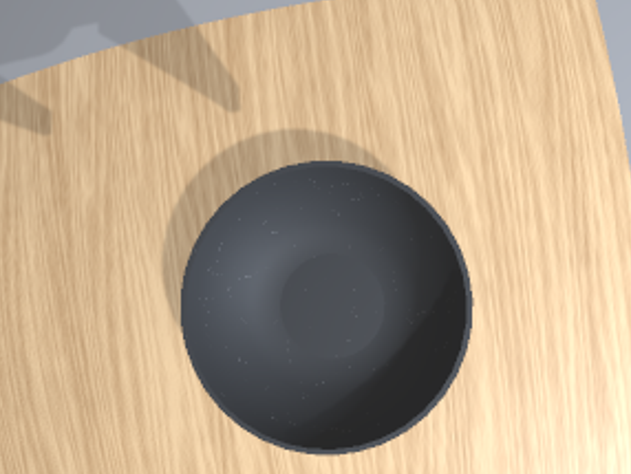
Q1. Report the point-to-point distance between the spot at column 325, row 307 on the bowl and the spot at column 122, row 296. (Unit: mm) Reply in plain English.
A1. The distance is about 124 millimeters.

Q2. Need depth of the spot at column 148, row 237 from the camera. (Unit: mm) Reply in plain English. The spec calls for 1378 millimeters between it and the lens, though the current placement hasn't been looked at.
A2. 364 millimeters or so.

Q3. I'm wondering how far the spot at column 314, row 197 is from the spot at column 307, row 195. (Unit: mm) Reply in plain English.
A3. They're about 4 millimeters apart.

